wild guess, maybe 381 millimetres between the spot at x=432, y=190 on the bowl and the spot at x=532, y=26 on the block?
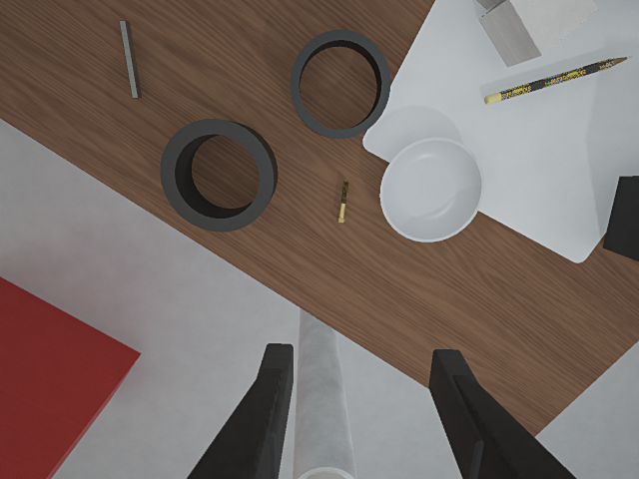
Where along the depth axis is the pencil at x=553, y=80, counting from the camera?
341 millimetres
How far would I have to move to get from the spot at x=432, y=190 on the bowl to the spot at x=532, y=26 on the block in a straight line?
158 millimetres
